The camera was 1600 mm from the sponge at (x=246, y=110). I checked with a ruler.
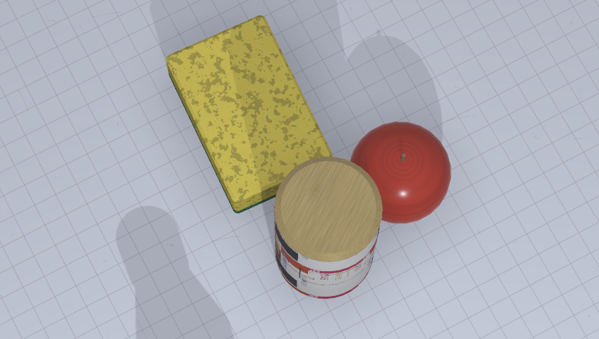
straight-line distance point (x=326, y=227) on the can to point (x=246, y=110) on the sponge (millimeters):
189
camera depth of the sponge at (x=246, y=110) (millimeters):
1600
